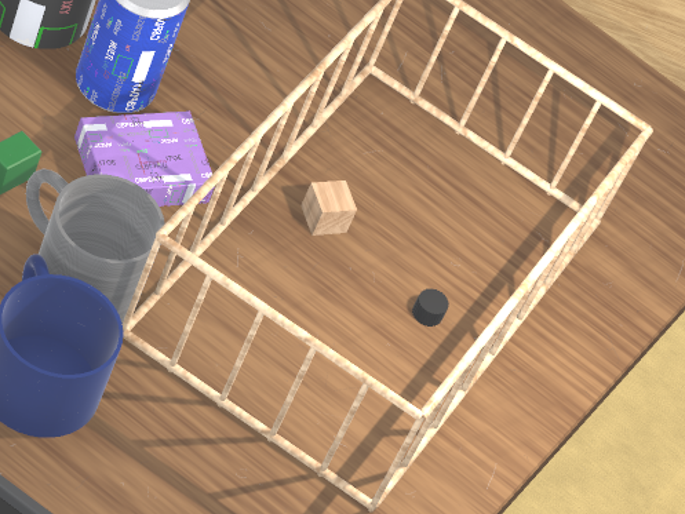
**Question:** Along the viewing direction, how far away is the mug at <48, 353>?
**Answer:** 209 cm

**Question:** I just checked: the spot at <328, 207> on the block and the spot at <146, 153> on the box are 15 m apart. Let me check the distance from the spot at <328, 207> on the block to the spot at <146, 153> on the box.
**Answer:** About 15 cm, going by the photo. Is 15 m a typo?

